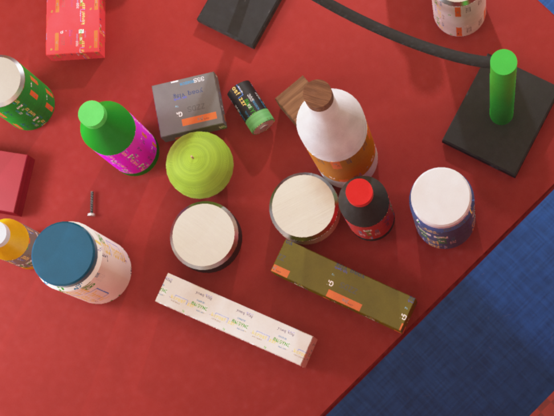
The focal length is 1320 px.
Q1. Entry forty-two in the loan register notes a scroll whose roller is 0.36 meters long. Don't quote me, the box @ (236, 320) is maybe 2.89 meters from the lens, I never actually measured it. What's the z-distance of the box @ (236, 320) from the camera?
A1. around 1.57 meters

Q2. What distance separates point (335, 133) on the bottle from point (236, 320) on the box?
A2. around 0.29 meters

